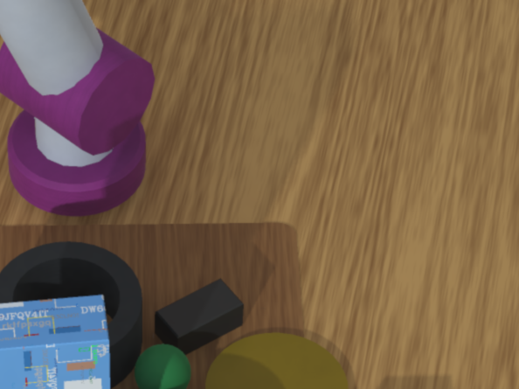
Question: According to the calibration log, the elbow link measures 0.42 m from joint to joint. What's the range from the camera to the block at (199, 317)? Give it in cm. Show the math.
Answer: Real size ≈ 3.7 cm
Edges: (187, 295), (211, 341)
Apparent size = √((211 - 187)² + (341 - 295)²) = 52 px
Focal length ≈ 2170 px
Depth = focal length · real size / apparent size = 2170 · 3.7 / 52 = 154.4 cm
